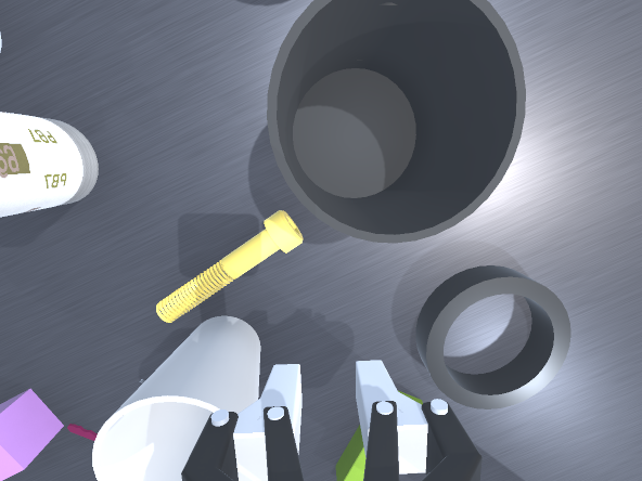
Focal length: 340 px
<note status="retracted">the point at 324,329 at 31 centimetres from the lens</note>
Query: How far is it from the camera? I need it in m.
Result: 0.248
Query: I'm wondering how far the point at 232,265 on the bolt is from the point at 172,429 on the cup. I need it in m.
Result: 0.099
